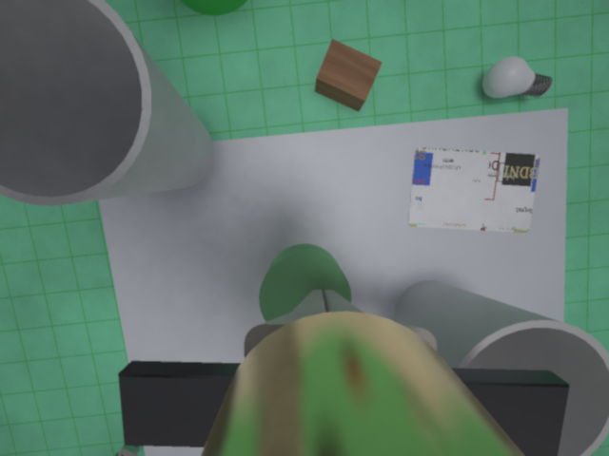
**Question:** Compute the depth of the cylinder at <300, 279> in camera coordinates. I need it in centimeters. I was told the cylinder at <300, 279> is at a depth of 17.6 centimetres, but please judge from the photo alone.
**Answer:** About 13.8 centimetres

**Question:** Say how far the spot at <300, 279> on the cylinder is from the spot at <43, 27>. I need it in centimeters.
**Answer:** About 14.8 centimetres

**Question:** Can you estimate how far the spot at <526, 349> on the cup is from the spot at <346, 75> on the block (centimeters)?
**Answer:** About 18.1 centimetres

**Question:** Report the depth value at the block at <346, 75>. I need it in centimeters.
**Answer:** About 14.3 centimetres

